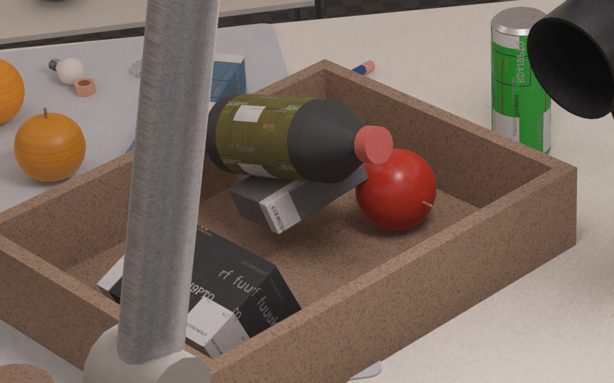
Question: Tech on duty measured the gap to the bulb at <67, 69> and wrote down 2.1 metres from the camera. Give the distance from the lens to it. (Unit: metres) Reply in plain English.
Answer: In camera coordinates, the bulb at <67, 69> has a depth of 2.1 metres.

